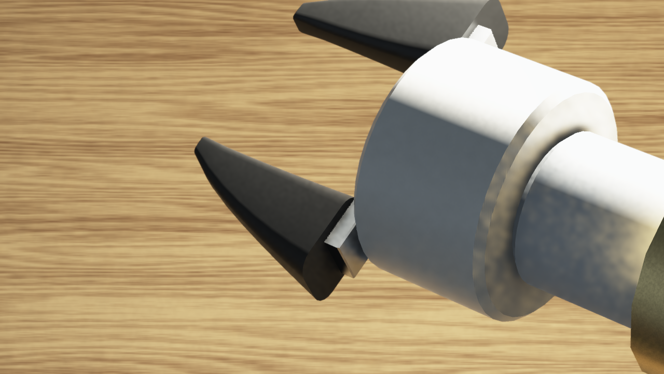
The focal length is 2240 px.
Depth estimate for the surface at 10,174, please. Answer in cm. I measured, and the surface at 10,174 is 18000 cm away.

About 120.4 cm, going by the photo. Is 18000 cm a typo?

